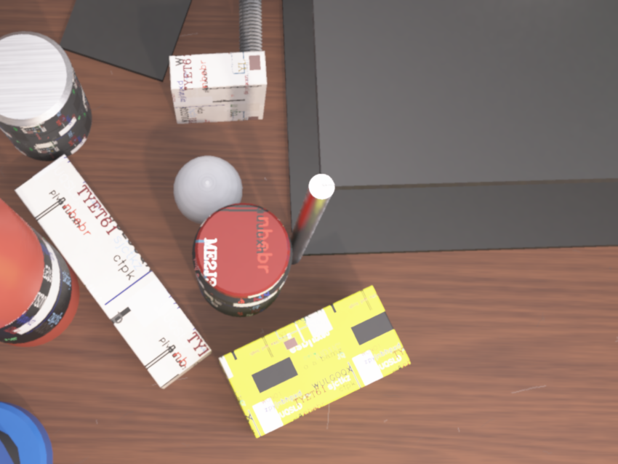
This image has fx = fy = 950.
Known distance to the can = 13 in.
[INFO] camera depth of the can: 13 in
